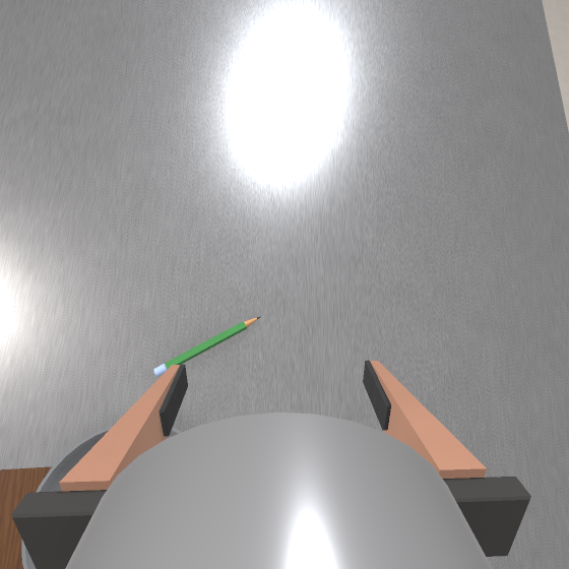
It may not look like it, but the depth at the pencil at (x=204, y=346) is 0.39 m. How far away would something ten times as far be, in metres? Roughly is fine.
3.9 m

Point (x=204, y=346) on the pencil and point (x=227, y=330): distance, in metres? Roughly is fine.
0.03 m

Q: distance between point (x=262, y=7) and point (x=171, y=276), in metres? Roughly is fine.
0.49 m

